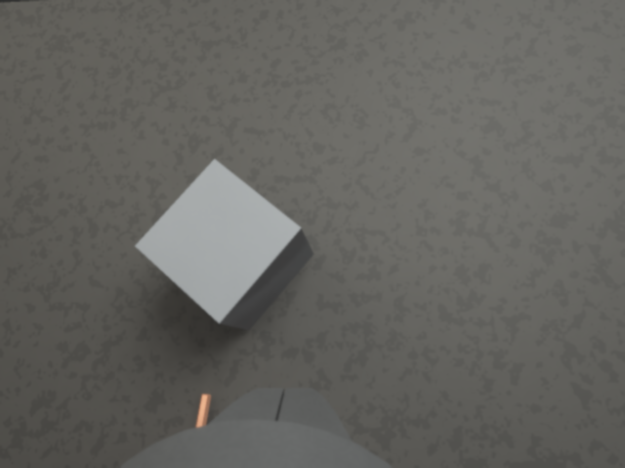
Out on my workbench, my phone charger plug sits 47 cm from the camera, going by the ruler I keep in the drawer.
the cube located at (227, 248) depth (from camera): 15.9 cm
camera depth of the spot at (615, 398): 17.2 cm
